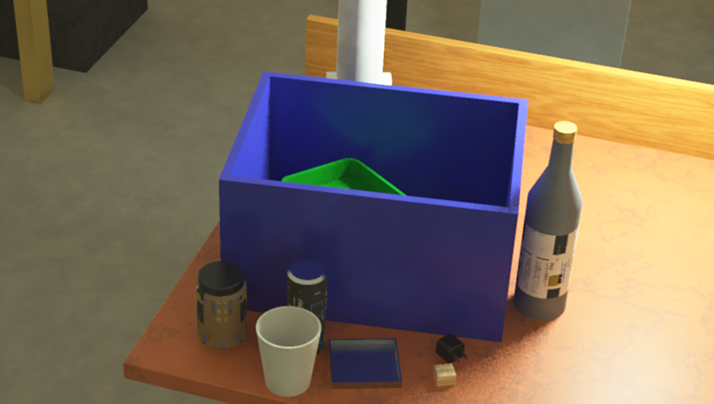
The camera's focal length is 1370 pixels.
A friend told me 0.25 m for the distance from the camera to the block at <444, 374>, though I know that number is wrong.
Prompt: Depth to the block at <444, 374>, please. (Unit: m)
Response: 1.83 m.

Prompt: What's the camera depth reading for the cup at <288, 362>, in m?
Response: 1.77 m.

